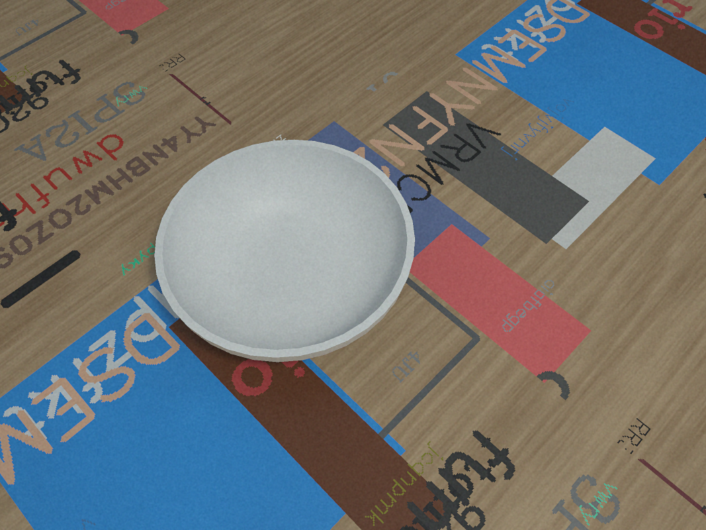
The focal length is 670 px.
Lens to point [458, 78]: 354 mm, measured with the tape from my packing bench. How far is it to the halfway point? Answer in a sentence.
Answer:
That would be 177 mm.
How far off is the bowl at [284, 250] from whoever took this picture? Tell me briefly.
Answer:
295 mm from the camera.
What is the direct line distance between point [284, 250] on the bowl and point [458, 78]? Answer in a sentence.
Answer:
It comes to 139 mm.
